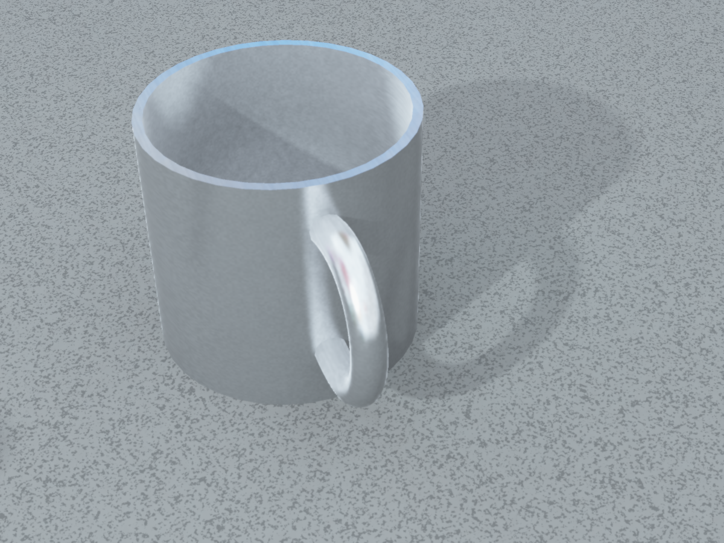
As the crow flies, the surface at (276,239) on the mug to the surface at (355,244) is 2.5 centimeters.
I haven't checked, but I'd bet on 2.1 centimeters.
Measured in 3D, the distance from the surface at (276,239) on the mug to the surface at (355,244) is 2.5 centimeters.
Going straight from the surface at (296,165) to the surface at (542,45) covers 18.3 centimeters.
